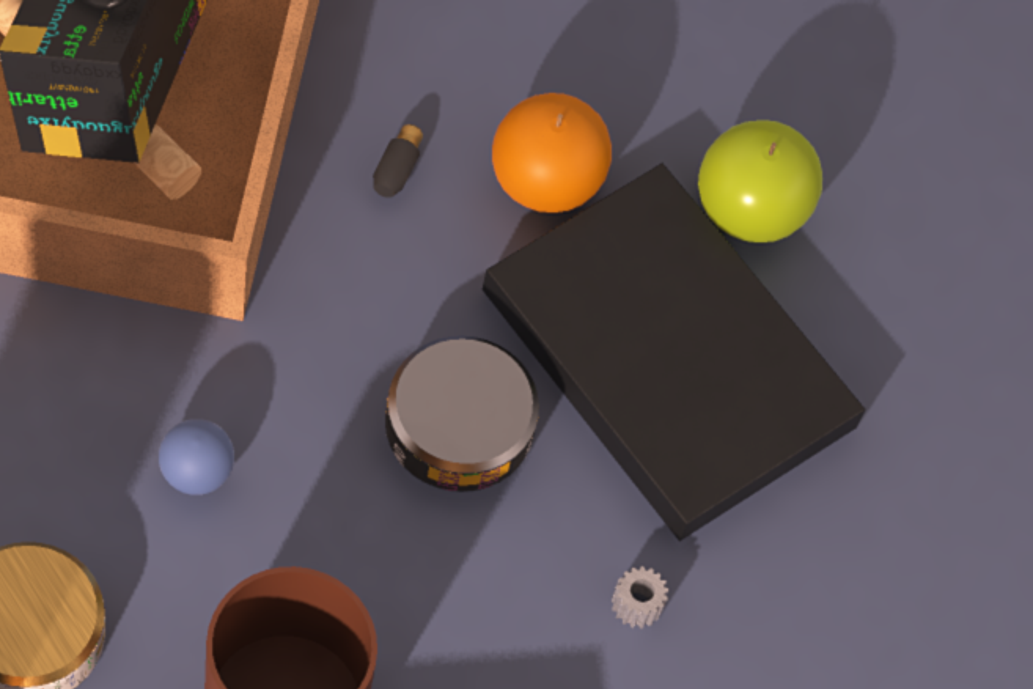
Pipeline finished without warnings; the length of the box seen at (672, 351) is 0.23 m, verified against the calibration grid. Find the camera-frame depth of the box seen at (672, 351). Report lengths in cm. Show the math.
Real size = 23.0 cm (as stated)
Opposite edges: (571, 219), (775, 479)
Size in the image = √((775 − 571)² + (479 − 219)²) = 330 px
Focal length ≈ 3060 px
Depth = focal length × real size / size in the image = 3060 × 23.0 / 330 = 213.3 cm
